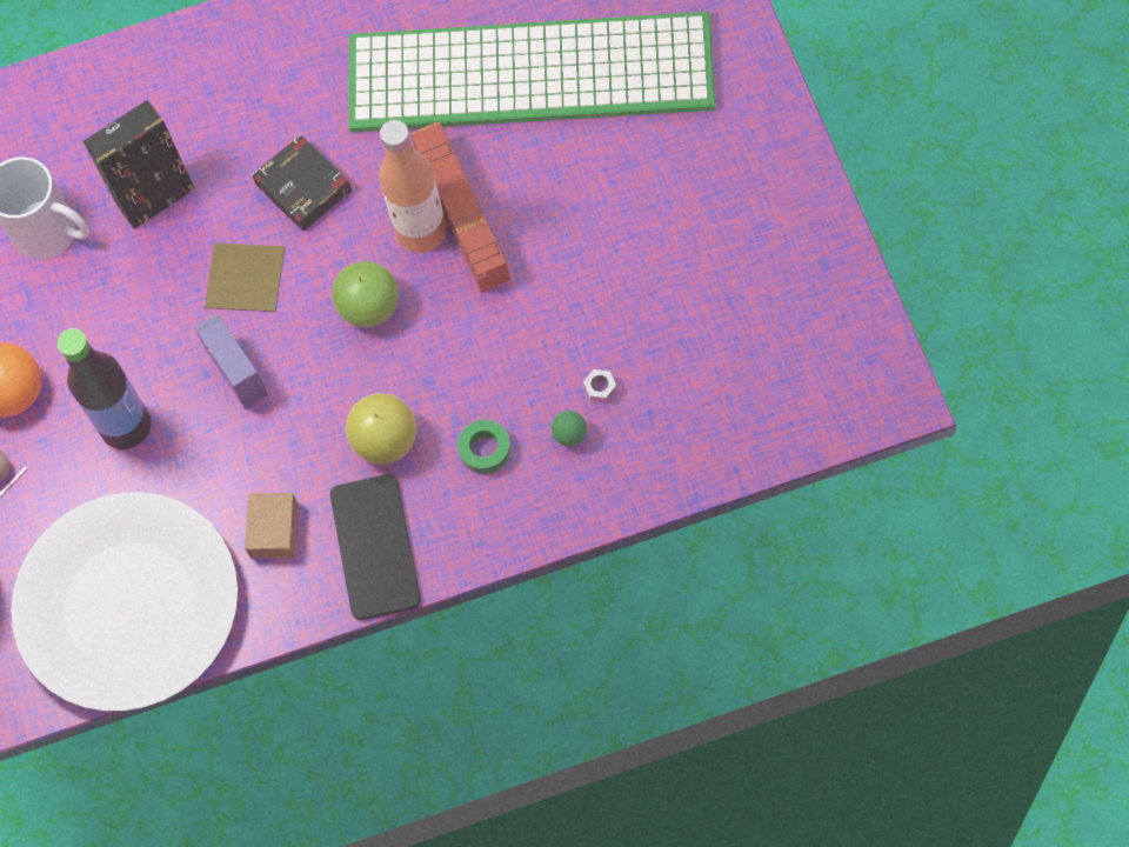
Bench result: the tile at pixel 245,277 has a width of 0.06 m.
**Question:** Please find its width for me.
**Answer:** 0.06 m

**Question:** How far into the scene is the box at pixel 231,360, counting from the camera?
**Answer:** approximately 1.92 m

